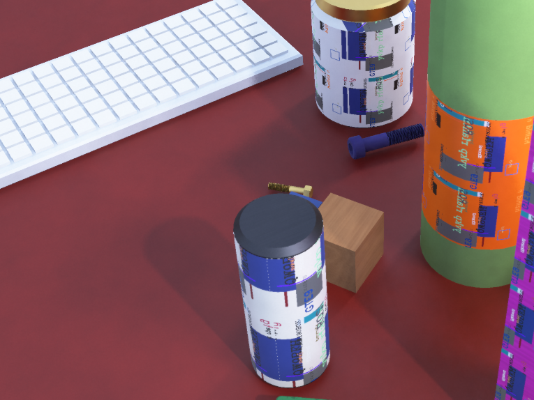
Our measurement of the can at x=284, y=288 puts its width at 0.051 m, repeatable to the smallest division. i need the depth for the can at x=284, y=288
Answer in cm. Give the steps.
Actual size ≈ 5.1 cm (your figure)
Edge pixels: (242, 293), (326, 288)
Size in pixels = √((326 − 242)² + (293 − 288)²) = 84 px
Focal length ≈ 990 px
Depth = focal length × actual size / size in pixels = 990 × 5.1 / 84 = 60.1 cm
